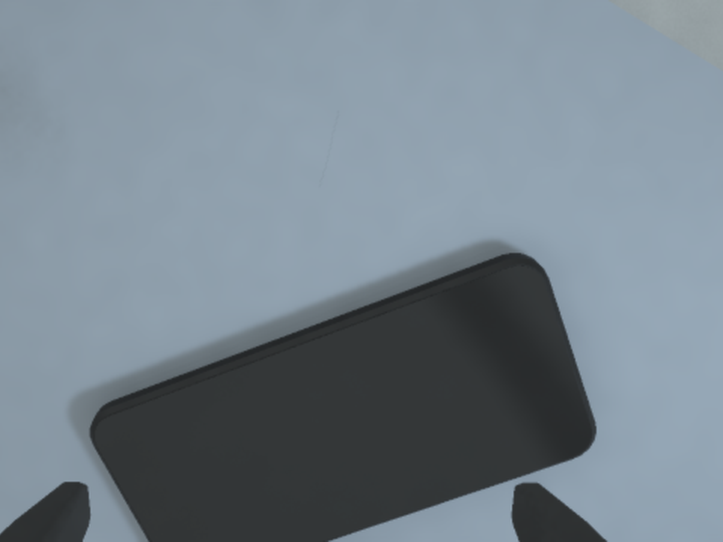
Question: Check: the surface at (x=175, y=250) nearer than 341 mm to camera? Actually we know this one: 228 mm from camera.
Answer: yes

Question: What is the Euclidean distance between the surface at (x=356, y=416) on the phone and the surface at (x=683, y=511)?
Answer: Straight line: 123 mm.

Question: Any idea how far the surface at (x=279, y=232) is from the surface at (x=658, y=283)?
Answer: It comes to 119 mm.

